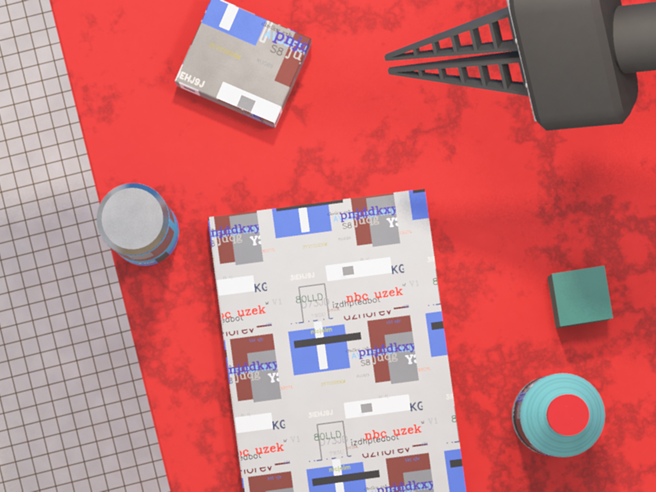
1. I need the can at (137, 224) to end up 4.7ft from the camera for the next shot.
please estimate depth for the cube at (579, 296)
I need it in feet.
6.5
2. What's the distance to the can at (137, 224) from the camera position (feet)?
6.2
